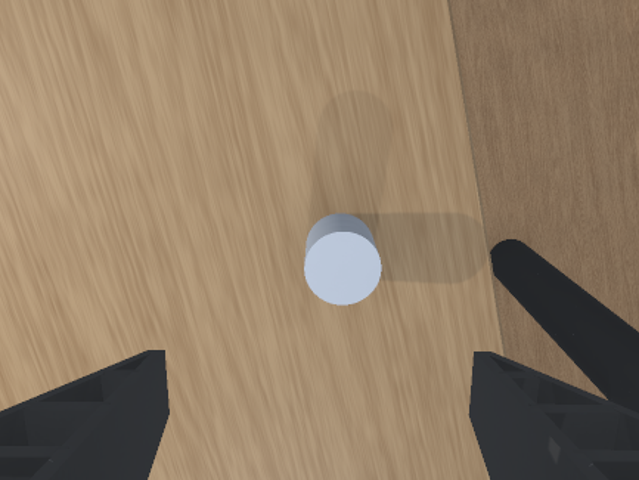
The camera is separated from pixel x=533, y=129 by 1136 millimetres.
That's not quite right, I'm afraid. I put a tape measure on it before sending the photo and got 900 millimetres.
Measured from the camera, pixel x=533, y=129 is 900 millimetres away.
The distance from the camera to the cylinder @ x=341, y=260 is 236 millimetres.
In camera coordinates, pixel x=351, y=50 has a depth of 246 millimetres.
